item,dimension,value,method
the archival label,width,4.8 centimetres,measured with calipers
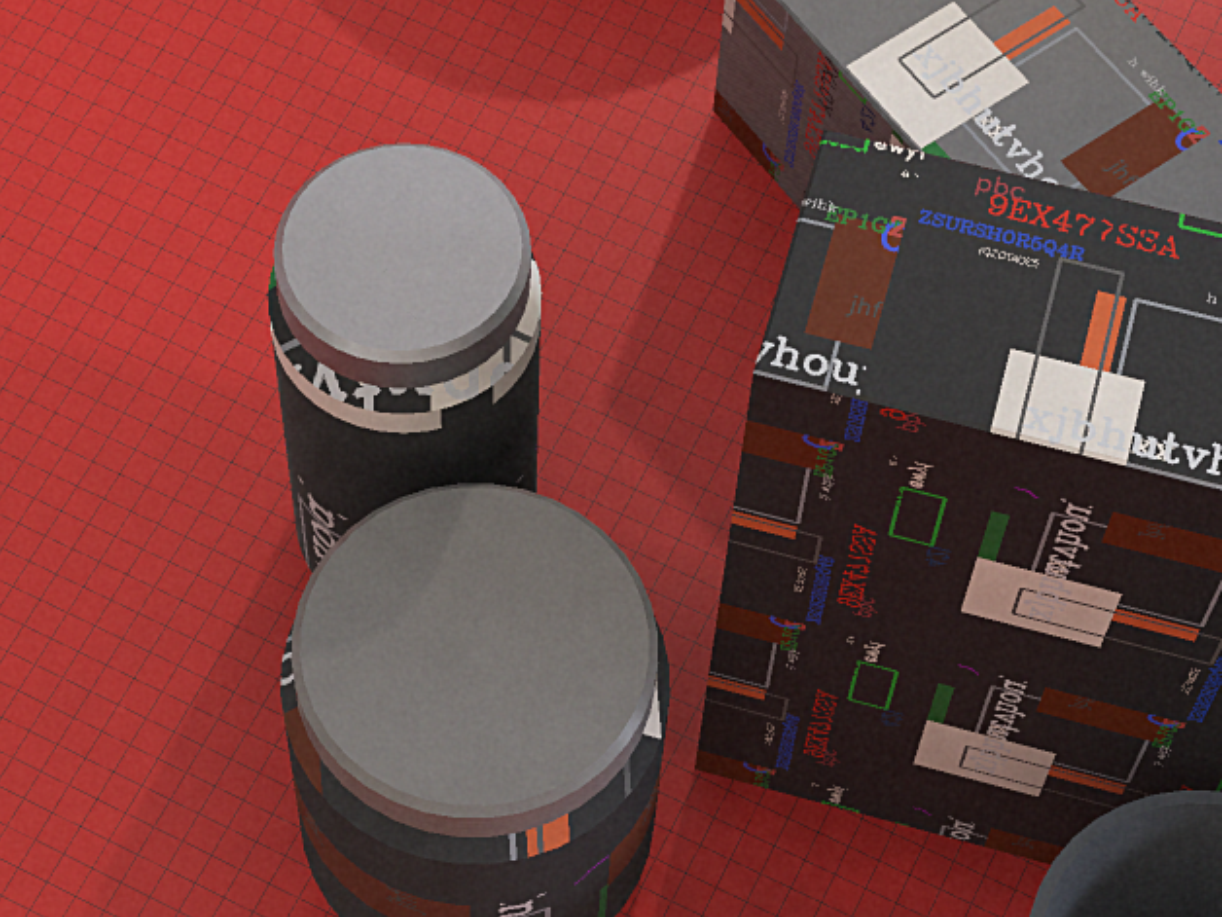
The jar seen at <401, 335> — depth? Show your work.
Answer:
Actual span ~ 5.8 cm
Endpoints: (277, 367), (540, 333)
Span in the image = sqrt((540 - 277)**2 + (367 - 333)**2) = 265 px
Focal length ~ 3140 px
Depth = focal length * actual span / span in the image = 3140 * 5.8 / 265 = 68.7 cm
